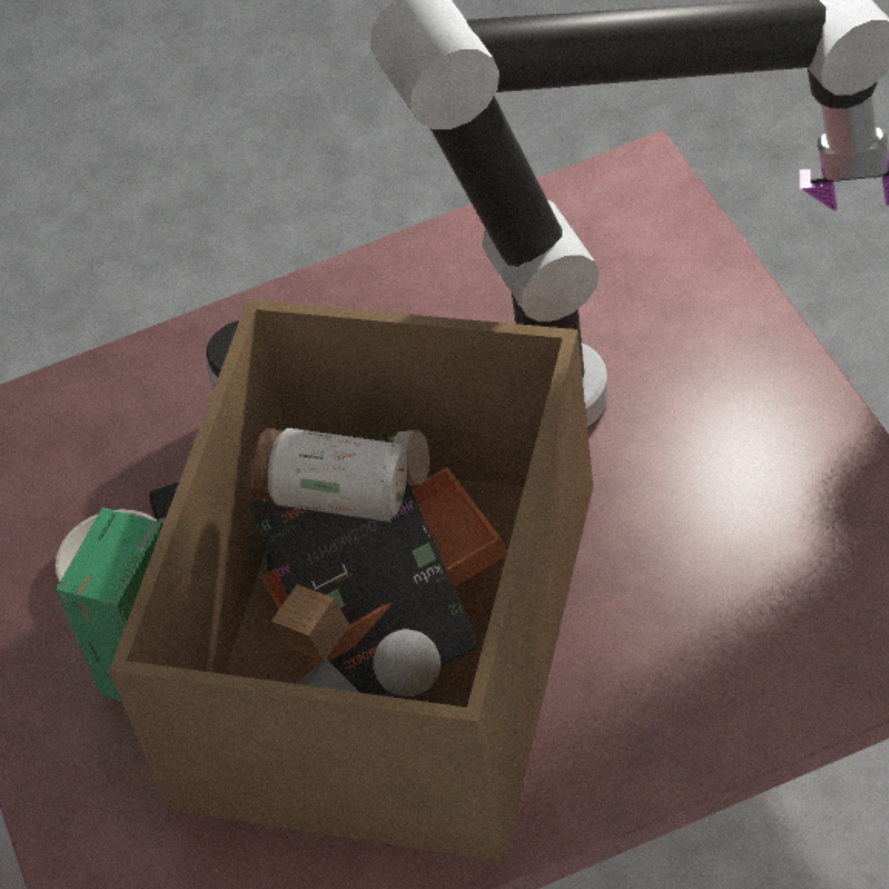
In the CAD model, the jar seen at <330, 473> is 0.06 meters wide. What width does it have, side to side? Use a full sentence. Width-wise, the jar seen at <330, 473> comes in at 0.06 meters.
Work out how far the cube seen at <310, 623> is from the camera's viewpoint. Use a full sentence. The range from the camera to the cube seen at <310, 623> is 1.73 meters.
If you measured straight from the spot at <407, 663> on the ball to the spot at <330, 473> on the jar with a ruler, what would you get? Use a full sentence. The 3D distance between the spot at <407, 663> on the ball and the spot at <330, 473> on the jar comes to 0.16 meters.
